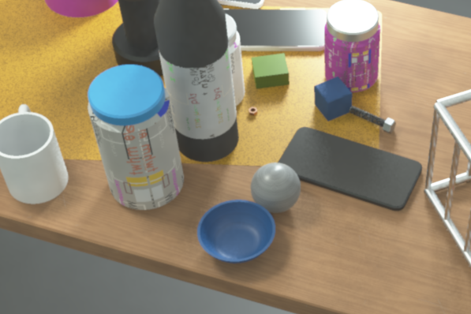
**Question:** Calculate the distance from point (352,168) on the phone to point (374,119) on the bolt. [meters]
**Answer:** About 0.081 meters.

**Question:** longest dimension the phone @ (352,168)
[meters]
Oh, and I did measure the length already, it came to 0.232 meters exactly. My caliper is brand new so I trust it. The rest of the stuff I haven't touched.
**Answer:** 0.232 meters.

